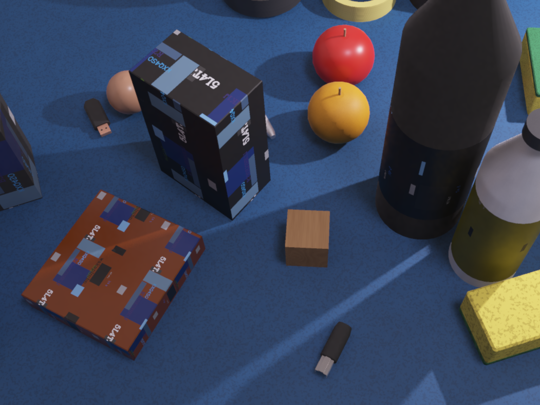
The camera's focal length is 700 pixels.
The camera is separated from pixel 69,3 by 88 cm.
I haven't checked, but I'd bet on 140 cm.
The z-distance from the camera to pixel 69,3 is 88 cm.
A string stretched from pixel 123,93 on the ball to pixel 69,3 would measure 21 cm.
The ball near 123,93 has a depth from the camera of 75 cm.
